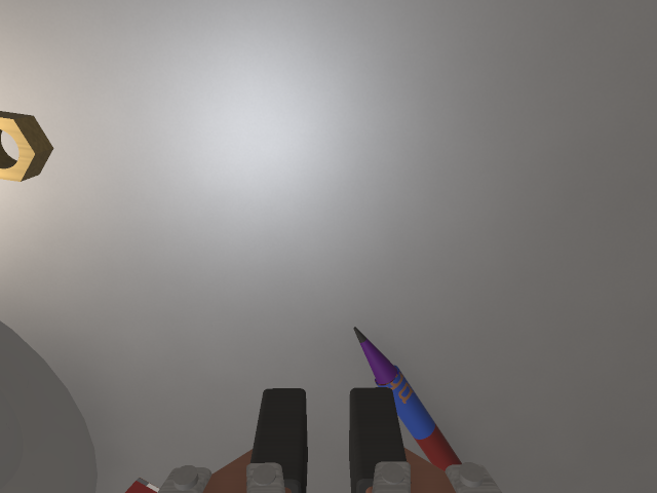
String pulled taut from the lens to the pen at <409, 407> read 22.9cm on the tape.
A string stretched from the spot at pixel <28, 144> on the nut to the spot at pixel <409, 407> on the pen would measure 20.5cm.
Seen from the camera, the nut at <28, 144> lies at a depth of 18.5cm.
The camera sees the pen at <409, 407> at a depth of 22.9cm.
